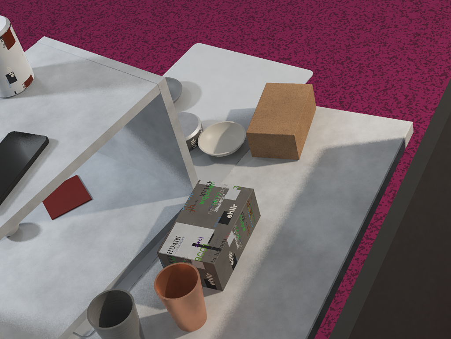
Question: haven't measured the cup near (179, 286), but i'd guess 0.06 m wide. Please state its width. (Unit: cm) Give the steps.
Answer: Depth ≈ 115.9 cm
Edges: (161, 301), (202, 293)
Size in pixels = √((202 − 161)² + (301 − 293)²) = 42 px
Focal length ≈ 820 px
Physical size = depth × size in pixels ÷ focal length = 115.9 × 42 ÷ 820 = 5.9 cm
